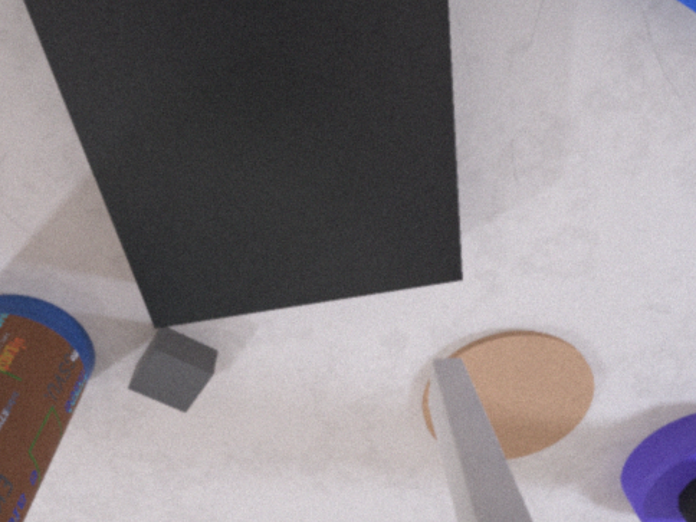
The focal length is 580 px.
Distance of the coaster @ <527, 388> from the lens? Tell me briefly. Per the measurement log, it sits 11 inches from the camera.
11 inches.
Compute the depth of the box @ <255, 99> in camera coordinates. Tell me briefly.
Depth: 6.9 inches.
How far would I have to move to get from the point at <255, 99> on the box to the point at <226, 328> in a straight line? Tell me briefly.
I get 4.5 inches.
